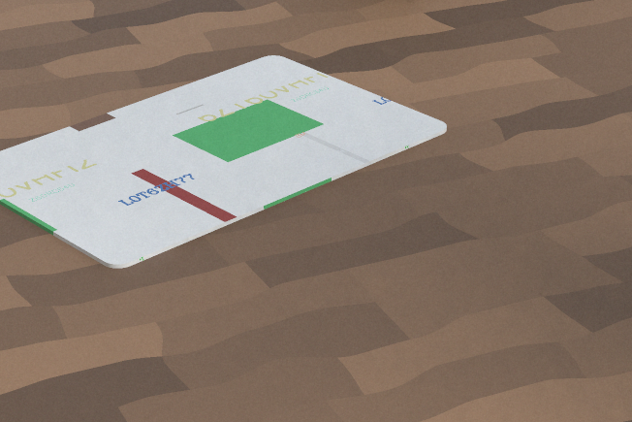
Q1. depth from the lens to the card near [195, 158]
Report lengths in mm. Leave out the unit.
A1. 350

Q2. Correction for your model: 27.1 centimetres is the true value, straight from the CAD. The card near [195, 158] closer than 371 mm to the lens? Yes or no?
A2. Yes

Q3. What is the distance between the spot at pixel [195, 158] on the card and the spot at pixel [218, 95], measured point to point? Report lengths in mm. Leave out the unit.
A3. 24

